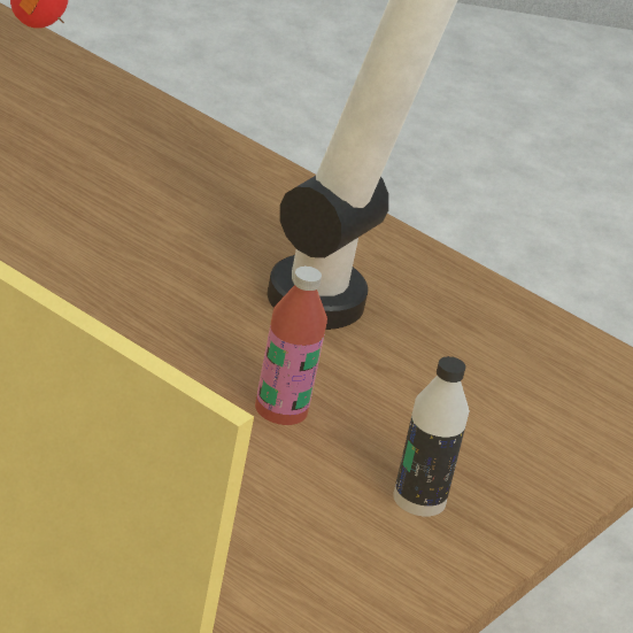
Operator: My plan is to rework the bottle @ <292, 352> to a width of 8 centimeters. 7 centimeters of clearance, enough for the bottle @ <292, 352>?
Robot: Yes
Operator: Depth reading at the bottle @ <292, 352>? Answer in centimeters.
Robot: 293
